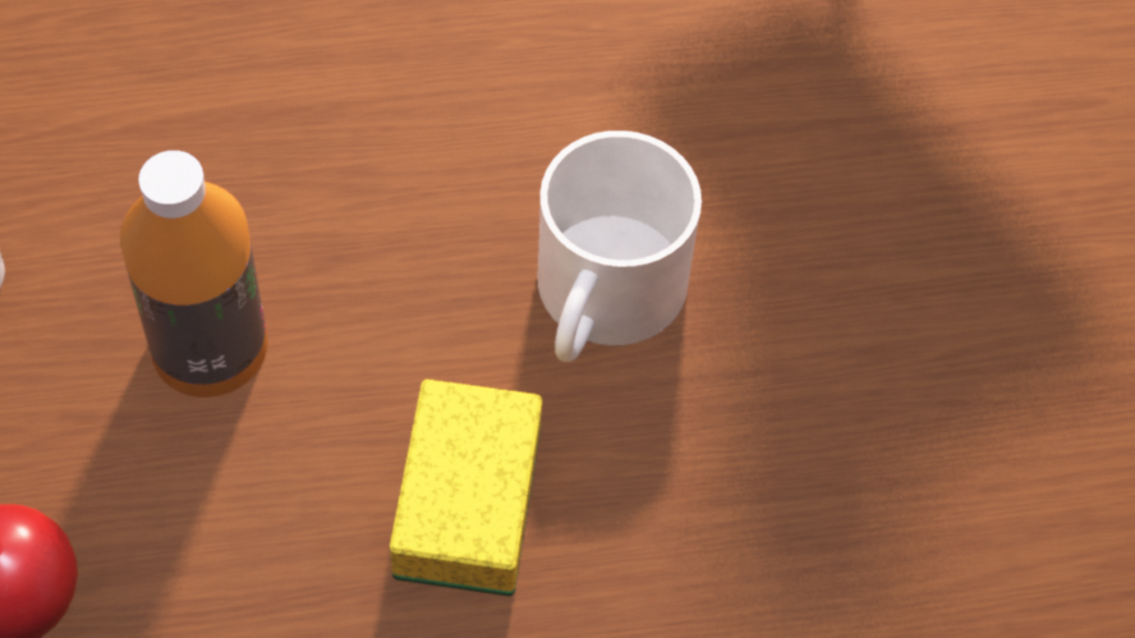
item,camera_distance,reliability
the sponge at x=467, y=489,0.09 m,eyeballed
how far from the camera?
1.04 m
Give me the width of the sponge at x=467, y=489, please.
0.06 m
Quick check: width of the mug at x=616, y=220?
0.08 m
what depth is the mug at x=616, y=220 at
1.17 m
